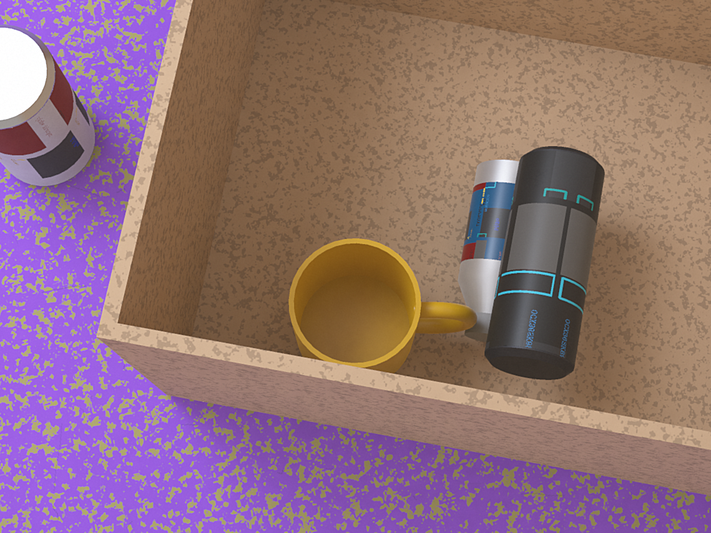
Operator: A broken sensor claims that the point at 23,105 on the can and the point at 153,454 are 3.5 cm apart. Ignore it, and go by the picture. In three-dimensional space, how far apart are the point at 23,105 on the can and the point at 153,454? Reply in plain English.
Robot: About 23.7 cm.
